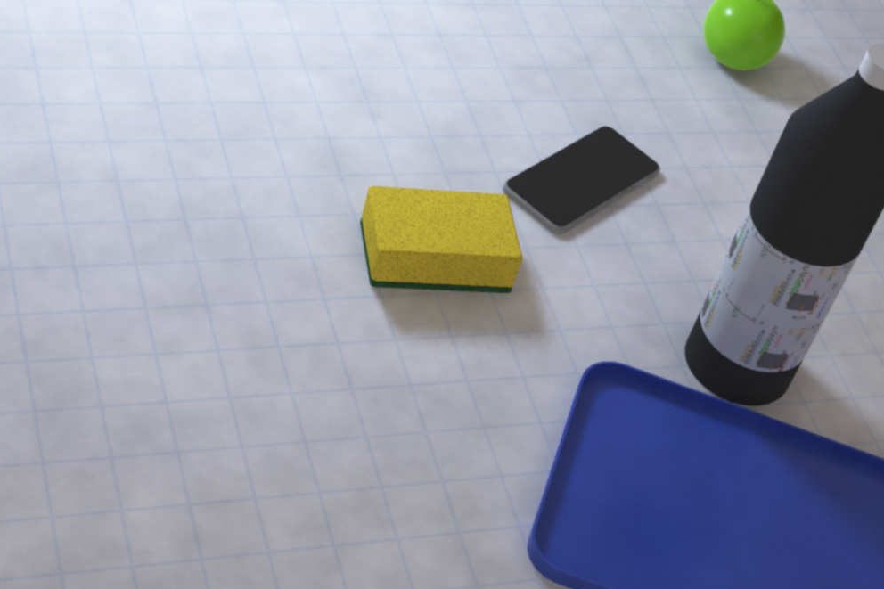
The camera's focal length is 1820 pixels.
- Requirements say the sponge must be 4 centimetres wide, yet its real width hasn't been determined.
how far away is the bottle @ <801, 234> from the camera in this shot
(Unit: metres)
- approximately 1.28 m
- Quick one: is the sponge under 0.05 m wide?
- no
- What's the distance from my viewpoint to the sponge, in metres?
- approximately 1.39 m
